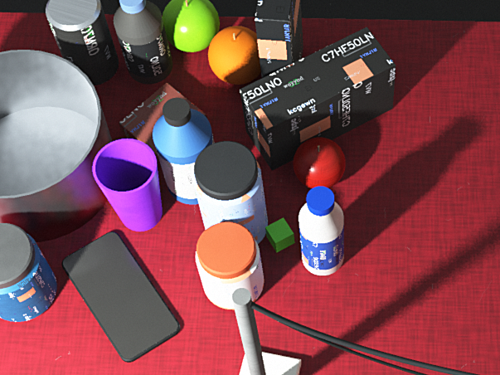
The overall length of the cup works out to 11 centimetres.
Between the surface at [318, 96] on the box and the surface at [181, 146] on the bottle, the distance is 18 centimetres.
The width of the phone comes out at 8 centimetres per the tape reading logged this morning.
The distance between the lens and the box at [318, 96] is 135 centimetres.
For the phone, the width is 8 centimetres.
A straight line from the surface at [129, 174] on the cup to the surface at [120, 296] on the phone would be 15 centimetres long.
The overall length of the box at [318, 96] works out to 21 centimetres.
